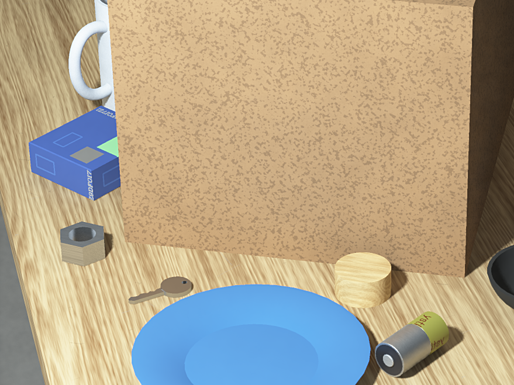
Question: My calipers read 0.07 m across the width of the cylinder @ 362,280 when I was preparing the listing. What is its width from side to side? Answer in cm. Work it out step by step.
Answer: Real size ≈ 7.0 cm (given)
There's nothing to calculate: the width is 7.0 cm.
